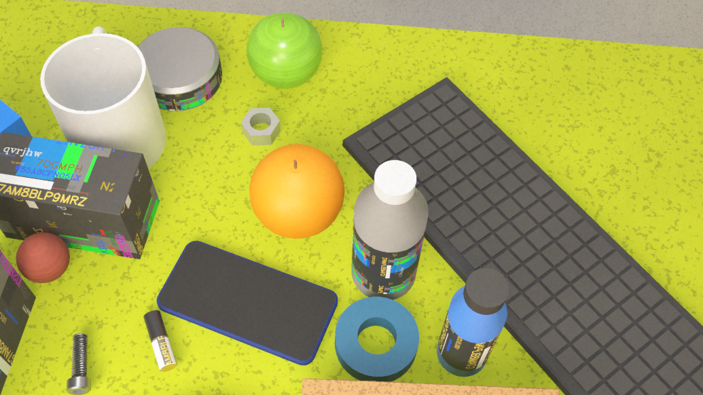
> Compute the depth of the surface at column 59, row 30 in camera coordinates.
85 cm
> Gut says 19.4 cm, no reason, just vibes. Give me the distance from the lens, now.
85 cm
